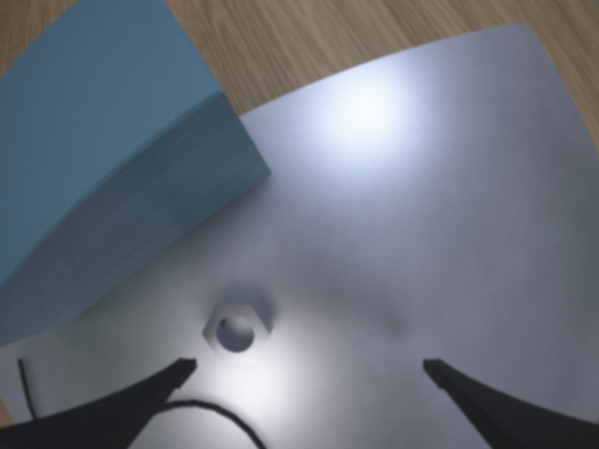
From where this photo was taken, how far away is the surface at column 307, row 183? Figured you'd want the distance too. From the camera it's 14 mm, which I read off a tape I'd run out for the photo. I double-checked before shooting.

14 mm can't be right. It looks like about 14.1 centimeters.

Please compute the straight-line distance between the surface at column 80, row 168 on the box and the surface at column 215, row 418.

13.5 centimeters

